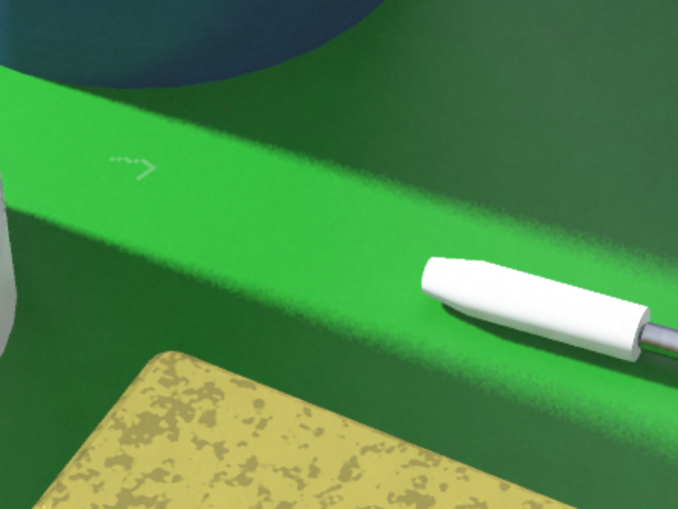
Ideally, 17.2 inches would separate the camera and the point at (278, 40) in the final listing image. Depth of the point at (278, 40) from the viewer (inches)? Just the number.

20.1

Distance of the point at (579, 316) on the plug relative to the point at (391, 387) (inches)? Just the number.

1.1

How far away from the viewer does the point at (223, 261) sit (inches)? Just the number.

19.1

